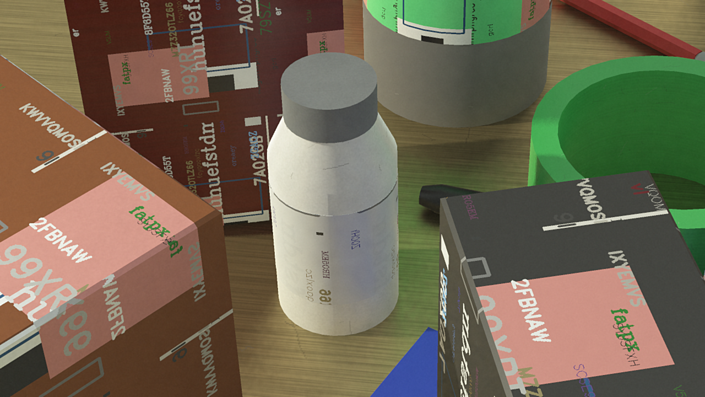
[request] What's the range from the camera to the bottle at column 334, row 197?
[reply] 462 millimeters
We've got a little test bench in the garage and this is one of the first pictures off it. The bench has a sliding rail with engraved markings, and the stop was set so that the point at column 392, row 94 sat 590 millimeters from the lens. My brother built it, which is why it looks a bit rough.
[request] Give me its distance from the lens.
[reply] 590 millimeters
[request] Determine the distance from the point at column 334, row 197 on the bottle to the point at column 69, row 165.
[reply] 184 millimeters
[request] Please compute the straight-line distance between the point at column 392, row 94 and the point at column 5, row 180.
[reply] 321 millimeters
